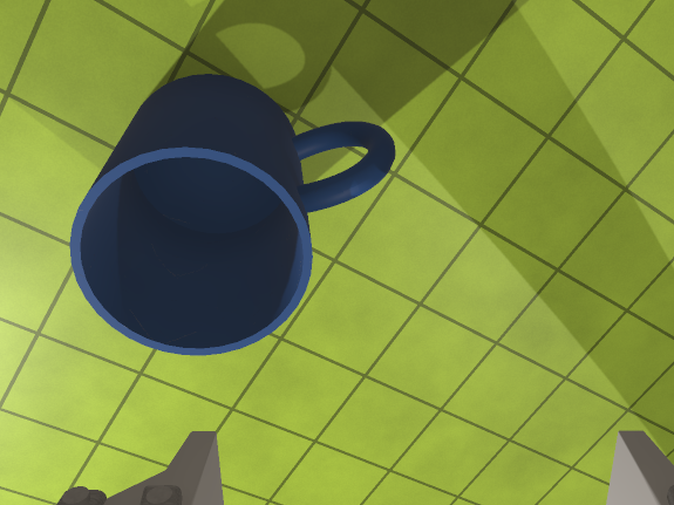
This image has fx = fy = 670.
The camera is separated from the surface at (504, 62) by 28.7 cm.
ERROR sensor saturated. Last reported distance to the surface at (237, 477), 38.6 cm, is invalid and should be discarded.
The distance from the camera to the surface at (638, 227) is 33.2 cm.
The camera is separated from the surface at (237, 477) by 38.4 cm.
